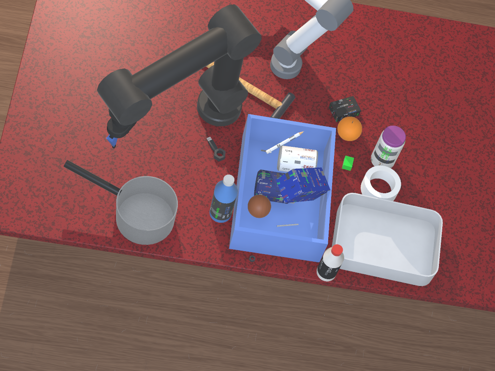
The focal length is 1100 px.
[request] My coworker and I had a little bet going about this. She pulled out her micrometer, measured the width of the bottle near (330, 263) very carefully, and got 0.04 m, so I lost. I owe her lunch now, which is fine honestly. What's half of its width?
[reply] That comes to 0.02 m.
